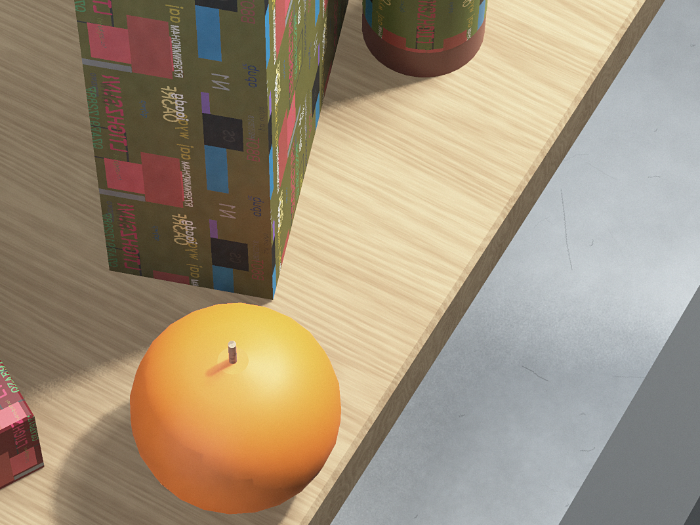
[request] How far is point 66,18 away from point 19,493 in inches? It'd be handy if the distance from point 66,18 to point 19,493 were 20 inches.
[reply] 7.5
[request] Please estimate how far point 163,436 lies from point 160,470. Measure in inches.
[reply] 0.5
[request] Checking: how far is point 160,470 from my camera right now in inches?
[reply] 32.3
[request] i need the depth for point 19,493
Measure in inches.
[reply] 33.6
